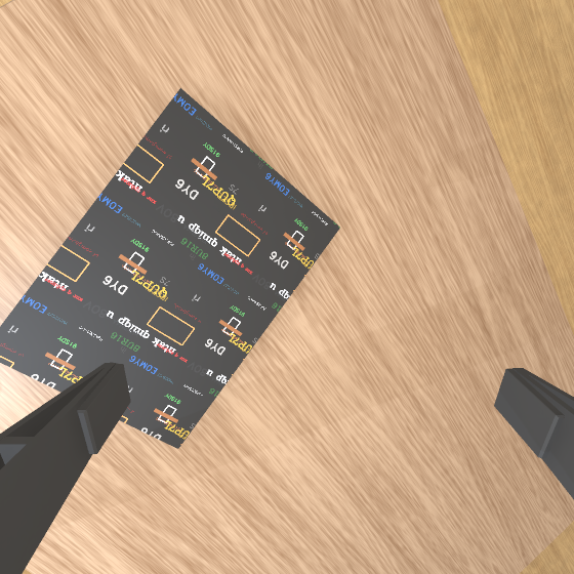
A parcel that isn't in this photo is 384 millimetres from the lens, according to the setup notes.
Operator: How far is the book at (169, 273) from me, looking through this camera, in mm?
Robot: 245 millimetres
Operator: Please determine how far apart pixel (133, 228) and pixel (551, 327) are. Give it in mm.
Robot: 460 millimetres
